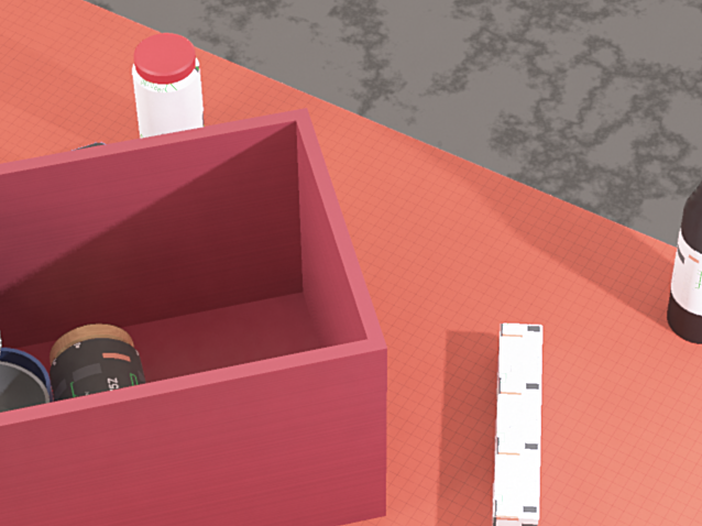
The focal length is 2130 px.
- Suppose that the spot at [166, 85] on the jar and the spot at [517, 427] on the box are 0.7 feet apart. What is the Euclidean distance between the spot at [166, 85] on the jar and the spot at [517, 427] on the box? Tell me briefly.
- 0.7 feet
